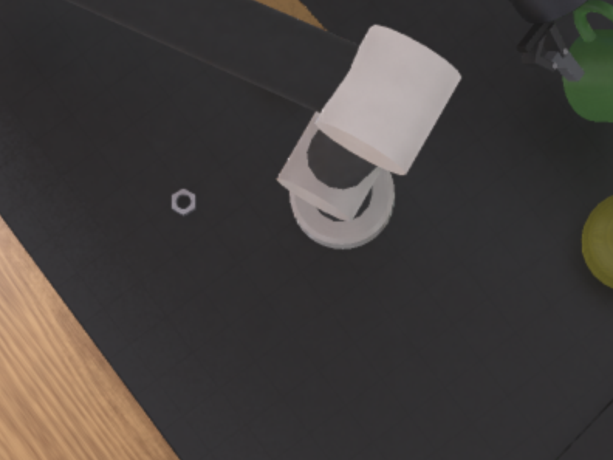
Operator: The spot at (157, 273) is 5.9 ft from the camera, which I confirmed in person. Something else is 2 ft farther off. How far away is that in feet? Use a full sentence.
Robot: That comes to 7.9 ft.
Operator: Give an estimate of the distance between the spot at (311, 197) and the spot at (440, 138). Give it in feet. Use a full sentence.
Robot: As the crow flies, the spot at (311, 197) to the spot at (440, 138) is 0.6 ft.
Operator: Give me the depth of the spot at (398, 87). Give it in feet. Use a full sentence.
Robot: Relative to the camera, the spot at (398, 87) sits at a depth of 4.4 ft.
